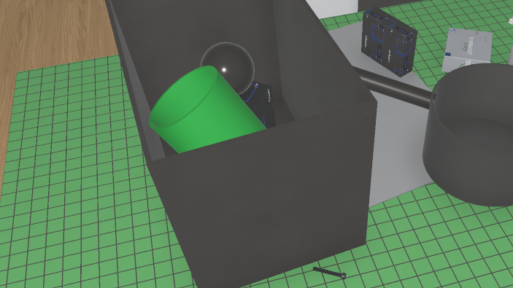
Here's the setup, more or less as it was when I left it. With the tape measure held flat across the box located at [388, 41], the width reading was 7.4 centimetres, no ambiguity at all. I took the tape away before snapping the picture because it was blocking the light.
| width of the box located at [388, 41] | 7.4 centimetres |
